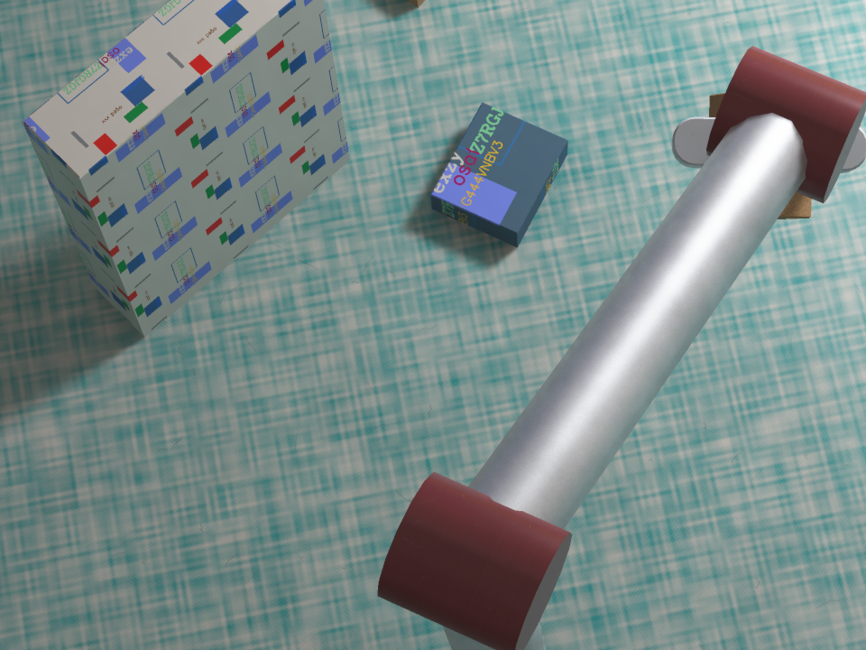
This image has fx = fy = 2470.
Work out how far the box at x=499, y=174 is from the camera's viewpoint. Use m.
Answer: ~1.8 metres.
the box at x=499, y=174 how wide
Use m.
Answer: ~0.07 metres.
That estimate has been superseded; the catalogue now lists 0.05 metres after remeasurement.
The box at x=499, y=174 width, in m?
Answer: 0.05 metres.
